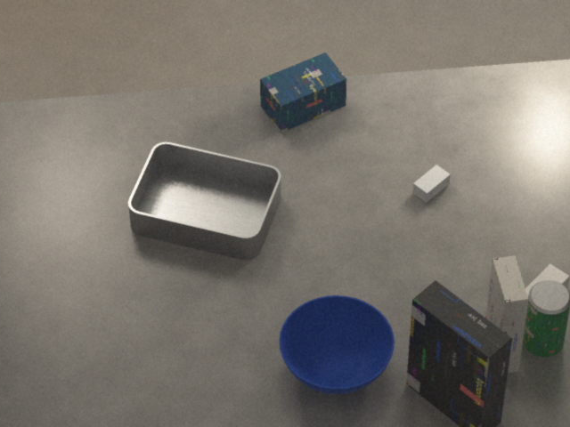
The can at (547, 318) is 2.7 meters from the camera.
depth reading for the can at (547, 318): 2.7 meters
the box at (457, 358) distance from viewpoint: 2.6 meters
